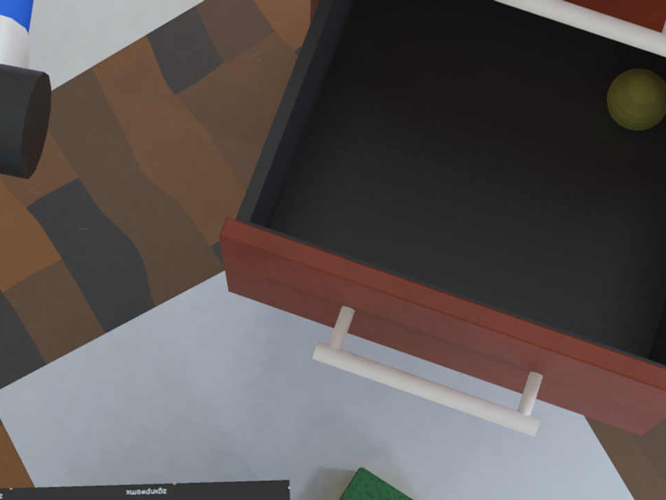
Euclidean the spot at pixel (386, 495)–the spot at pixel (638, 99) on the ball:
40.6 cm
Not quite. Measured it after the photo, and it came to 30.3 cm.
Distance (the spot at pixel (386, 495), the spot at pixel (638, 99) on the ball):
30.3 cm
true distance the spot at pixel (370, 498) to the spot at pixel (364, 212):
23.5 cm
